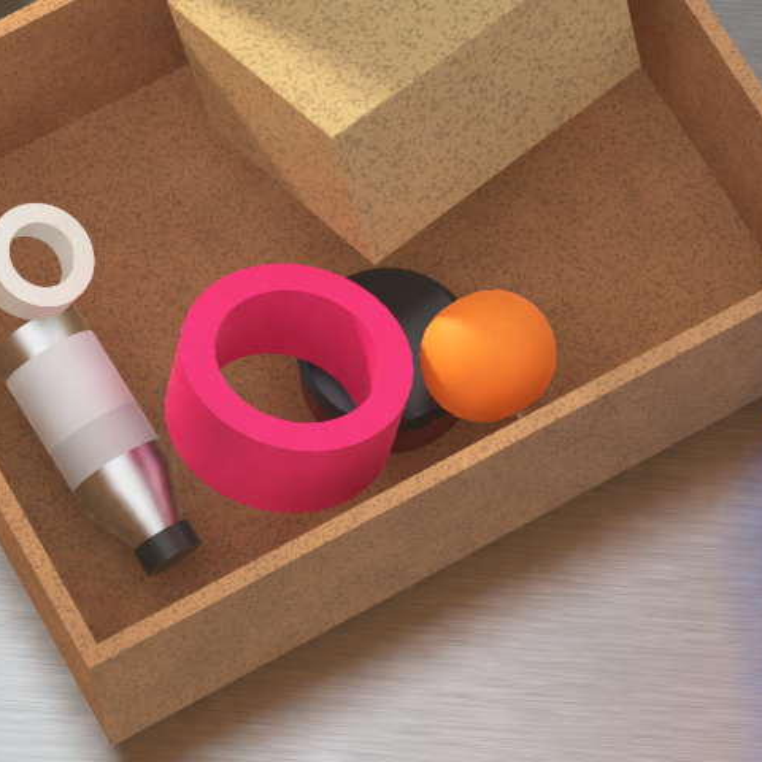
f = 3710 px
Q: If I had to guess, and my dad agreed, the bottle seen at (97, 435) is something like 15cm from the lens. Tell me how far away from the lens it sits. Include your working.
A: True span ≈ 4.7 cm
Edge pixels: (59, 469), (145, 416)
Apparent span = √((145 − 59)² + (469 − 416)²) = 101 px
Distance = focal length × true span ÷ apparent span = 3710 × 4.7 ÷ 101 = 172.6 cm
